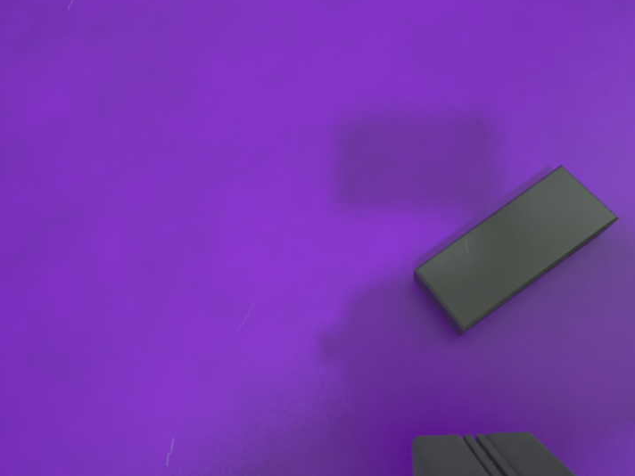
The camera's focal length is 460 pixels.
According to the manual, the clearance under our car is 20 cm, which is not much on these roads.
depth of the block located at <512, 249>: 17 cm.
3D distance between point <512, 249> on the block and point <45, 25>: 31 cm.
